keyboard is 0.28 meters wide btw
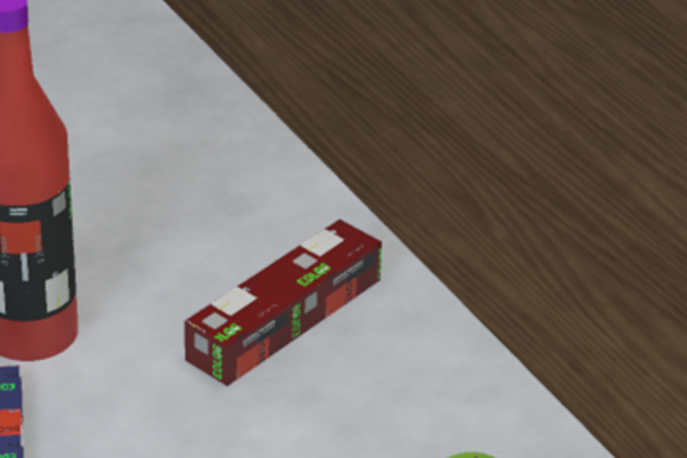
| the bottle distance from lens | 1.57 meters |
